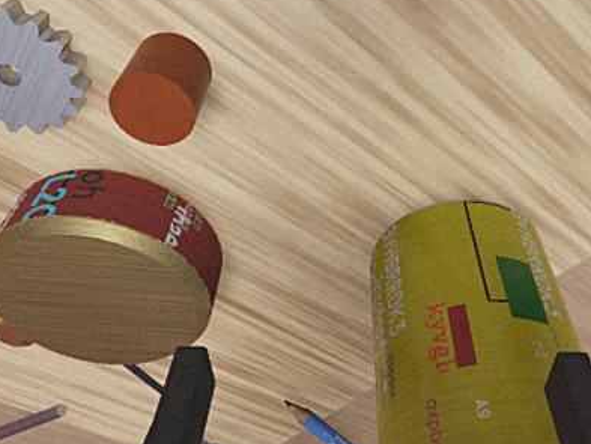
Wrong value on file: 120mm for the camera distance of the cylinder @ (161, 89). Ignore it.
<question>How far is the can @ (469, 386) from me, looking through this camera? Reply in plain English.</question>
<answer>About 157mm.</answer>
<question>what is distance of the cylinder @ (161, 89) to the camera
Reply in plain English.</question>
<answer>Roughly 163mm from the viewpoint.</answer>
